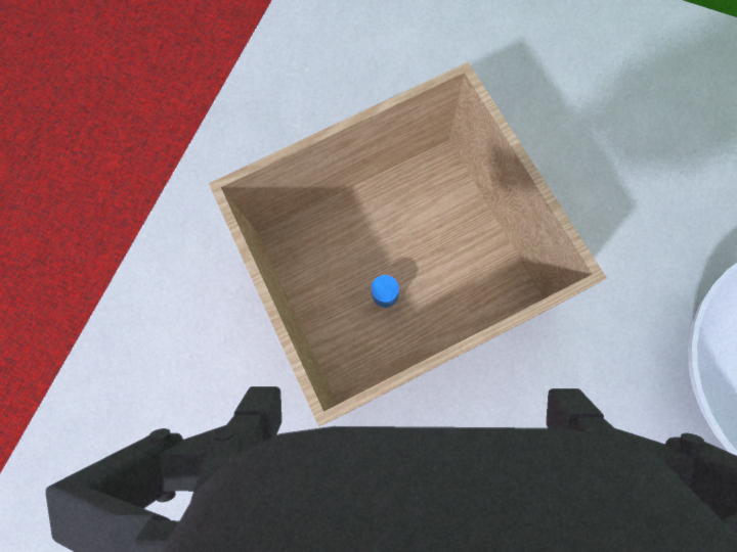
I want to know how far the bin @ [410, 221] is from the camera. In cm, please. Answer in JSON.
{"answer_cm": 36.4}
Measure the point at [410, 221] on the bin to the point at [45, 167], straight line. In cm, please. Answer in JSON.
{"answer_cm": 147.4}
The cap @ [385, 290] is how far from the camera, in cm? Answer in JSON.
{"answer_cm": 33.1}
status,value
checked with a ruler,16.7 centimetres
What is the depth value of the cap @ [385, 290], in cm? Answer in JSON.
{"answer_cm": 16.7}
